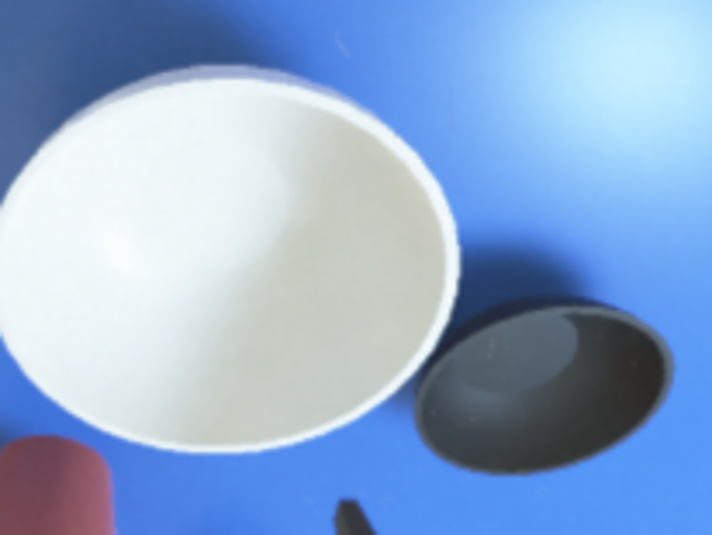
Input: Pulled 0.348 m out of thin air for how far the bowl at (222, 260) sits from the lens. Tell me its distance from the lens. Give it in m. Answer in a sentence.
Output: The bowl at (222, 260) sits 0.278 m from the camera.
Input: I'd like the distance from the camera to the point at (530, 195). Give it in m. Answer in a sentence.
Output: The camera sees the point at (530, 195) at a depth of 0.292 m.
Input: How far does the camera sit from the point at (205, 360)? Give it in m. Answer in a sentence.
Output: The z-distance from the camera to the point at (205, 360) is 0.278 m.
